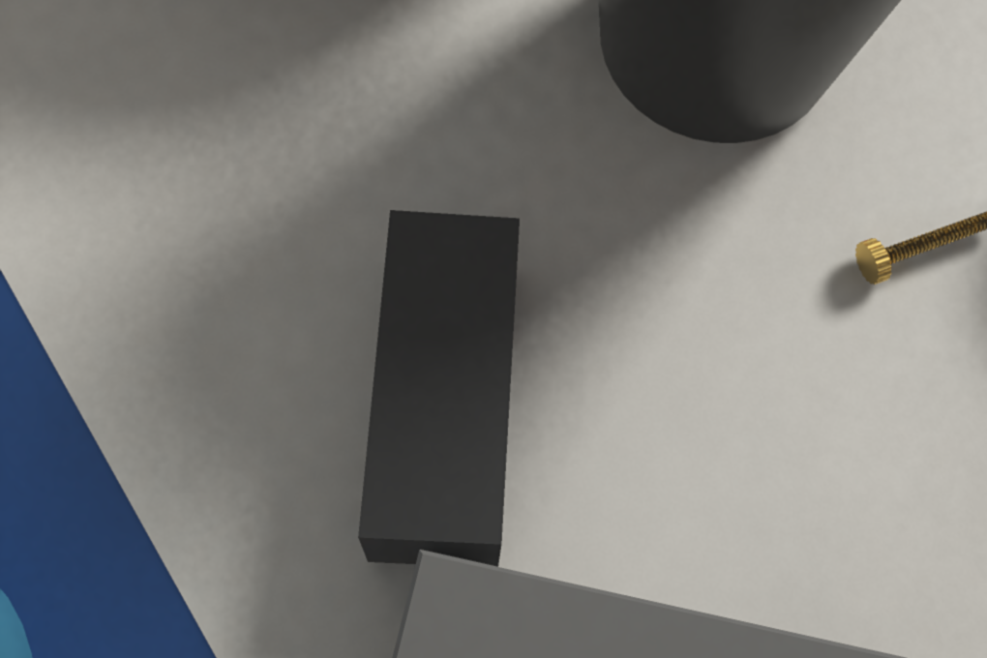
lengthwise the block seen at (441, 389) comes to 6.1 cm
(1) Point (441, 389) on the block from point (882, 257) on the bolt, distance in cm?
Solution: 9.4 cm
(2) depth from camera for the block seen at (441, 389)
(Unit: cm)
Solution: 22.9 cm
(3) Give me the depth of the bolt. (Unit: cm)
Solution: 26.3 cm
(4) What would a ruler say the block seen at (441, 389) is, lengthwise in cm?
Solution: 6.1 cm
